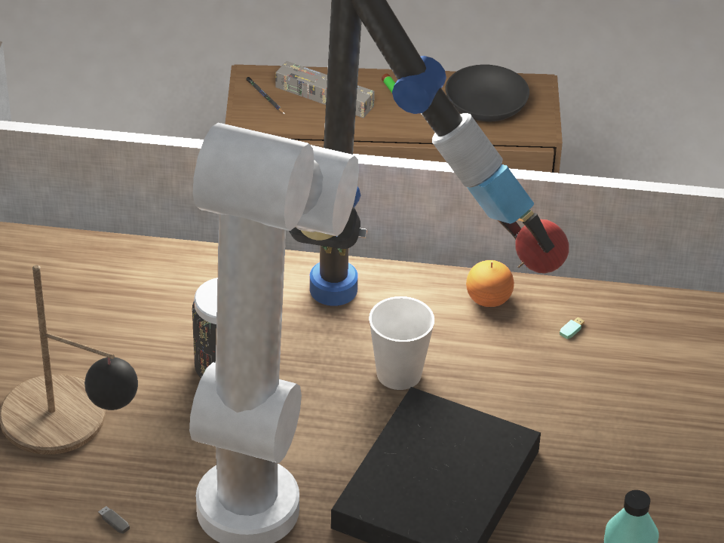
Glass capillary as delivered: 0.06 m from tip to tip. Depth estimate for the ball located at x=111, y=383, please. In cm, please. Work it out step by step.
Physical size ~ 6.5 cm
Edges: (84, 383), (137, 383)
Size in pixels = 137 - 84 = 53 px
Focal length ~ 2130 px
Depth = focal length * physical size / size in pixels = 2130 * 6.5 / 53 = 261.2 cm
